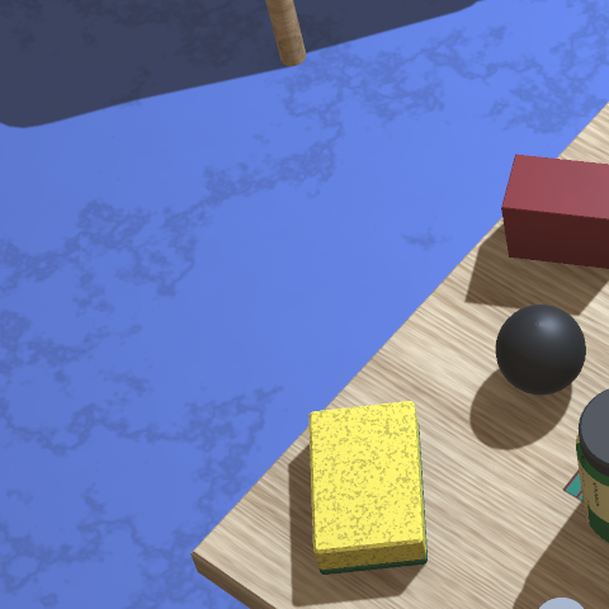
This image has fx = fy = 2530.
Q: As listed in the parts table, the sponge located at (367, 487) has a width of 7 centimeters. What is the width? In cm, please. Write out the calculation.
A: True size = 7.0 cm (your figure)
No estimate is needed, so the answer is 7.0 cm.
